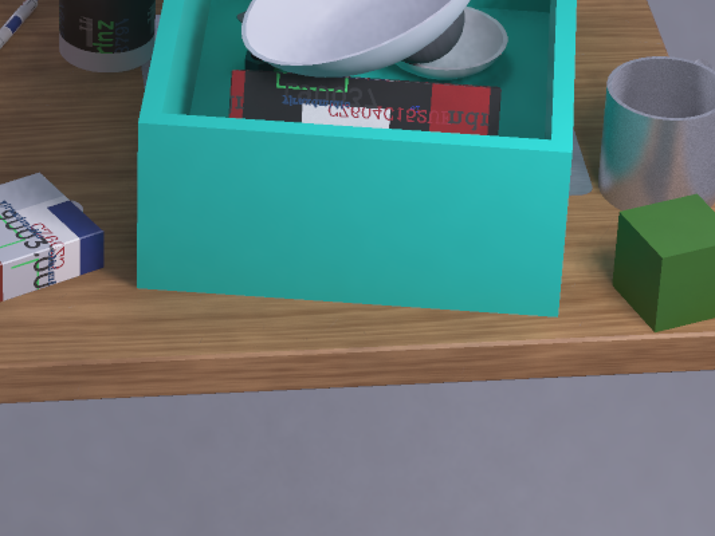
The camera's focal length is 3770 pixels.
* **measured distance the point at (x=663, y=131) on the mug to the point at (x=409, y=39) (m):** 0.2
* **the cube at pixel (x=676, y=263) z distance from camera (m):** 2.3
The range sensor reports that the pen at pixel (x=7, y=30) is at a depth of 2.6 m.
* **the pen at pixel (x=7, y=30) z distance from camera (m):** 2.6
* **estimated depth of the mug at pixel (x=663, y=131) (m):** 2.4
